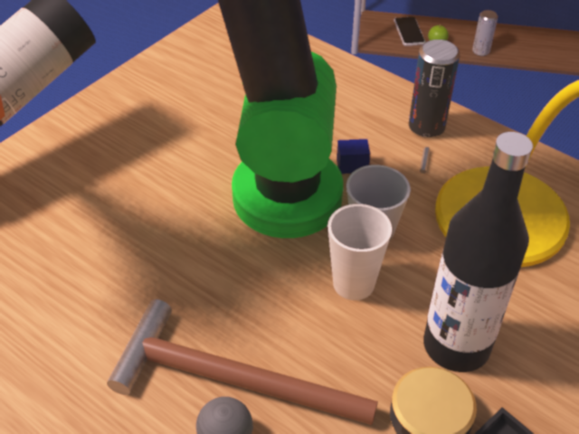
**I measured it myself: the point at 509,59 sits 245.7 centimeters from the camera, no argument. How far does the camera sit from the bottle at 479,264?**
The camera is 74.1 centimeters from the bottle at 479,264.

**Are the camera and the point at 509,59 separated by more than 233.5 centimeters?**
Yes

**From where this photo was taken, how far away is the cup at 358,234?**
The camera is 93.2 centimeters from the cup at 358,234.

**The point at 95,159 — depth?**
109.8 centimeters from the camera.

